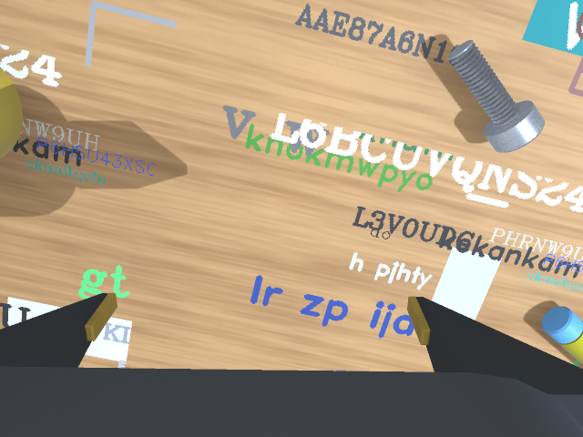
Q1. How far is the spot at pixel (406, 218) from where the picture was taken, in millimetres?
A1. 239 millimeters.

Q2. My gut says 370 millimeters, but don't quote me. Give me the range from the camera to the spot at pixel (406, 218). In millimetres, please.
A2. 239 millimeters.

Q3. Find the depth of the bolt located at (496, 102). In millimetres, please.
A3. 204 millimeters.

